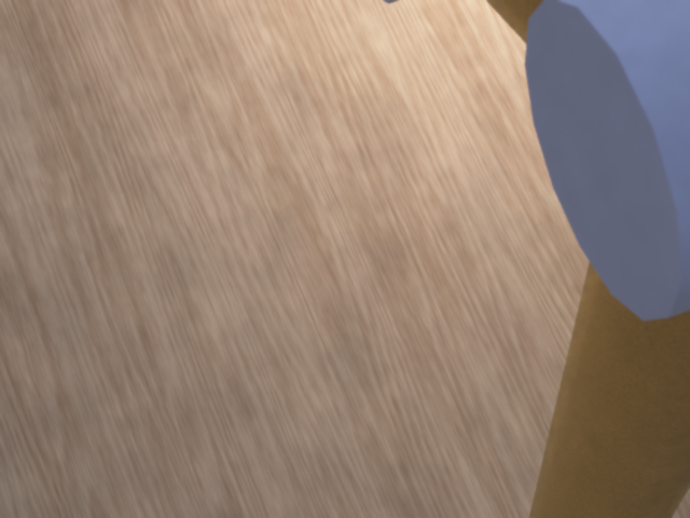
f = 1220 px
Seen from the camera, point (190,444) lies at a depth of 948 mm.
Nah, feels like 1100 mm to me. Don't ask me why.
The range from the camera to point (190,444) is 948 mm.
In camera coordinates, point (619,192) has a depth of 278 mm.
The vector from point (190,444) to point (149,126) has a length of 272 mm.
